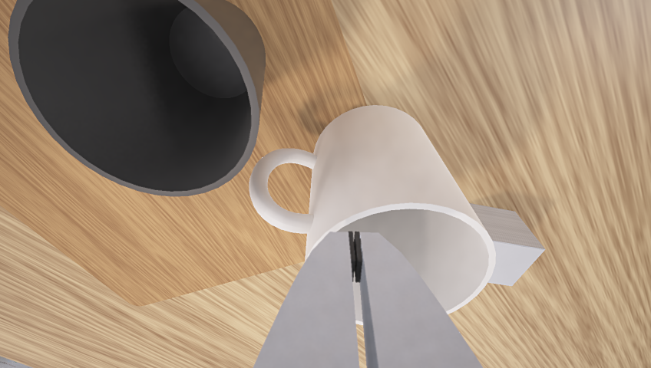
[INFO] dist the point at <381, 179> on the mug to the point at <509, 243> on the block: 150 mm
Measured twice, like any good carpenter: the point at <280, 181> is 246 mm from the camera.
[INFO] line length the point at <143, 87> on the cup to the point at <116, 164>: 53 mm
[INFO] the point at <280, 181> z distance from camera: 246 mm
